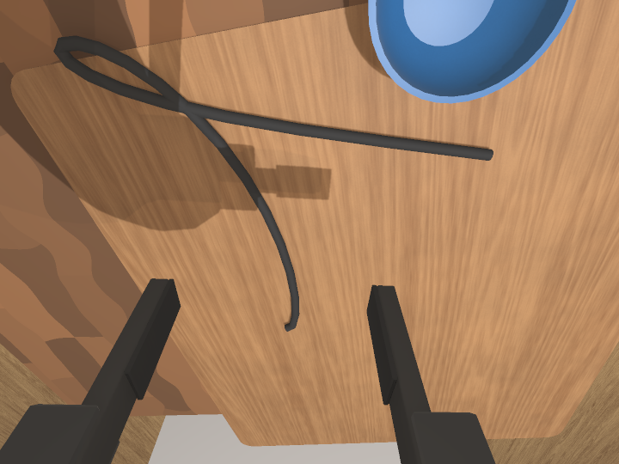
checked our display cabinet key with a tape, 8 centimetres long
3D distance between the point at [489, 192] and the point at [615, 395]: 224 centimetres
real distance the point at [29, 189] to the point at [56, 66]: 10 centimetres
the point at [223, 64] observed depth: 18 centimetres
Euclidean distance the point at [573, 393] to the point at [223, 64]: 46 centimetres
